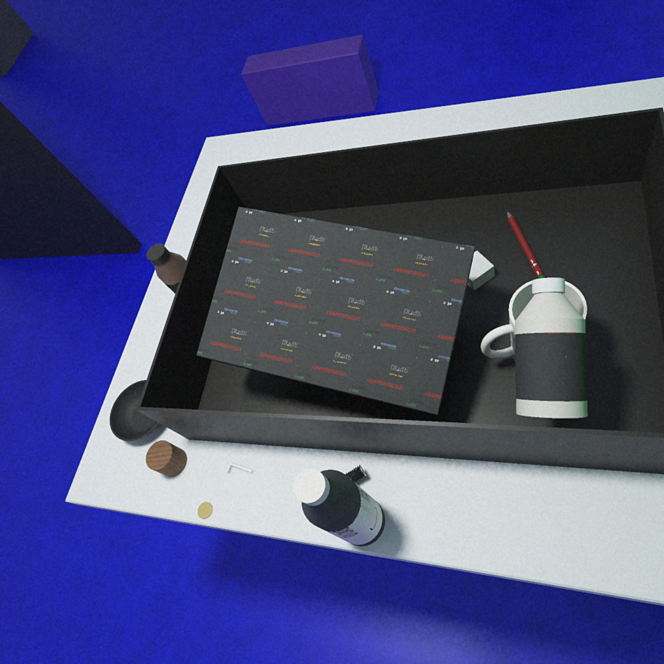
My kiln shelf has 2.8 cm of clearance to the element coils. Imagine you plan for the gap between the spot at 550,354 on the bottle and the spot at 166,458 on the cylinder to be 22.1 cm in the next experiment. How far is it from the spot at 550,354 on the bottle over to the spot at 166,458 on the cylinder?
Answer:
49.1 cm
